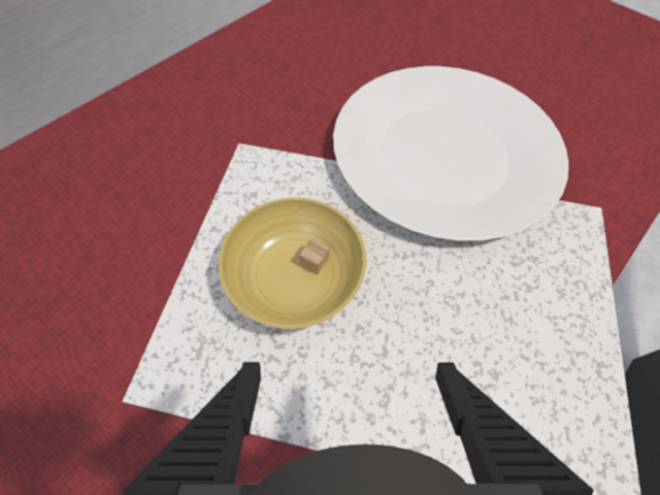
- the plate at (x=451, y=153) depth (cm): 41.2
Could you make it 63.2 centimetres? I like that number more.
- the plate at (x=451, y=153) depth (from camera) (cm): 41.2
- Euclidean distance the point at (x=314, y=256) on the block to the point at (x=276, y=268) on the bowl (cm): 3.8
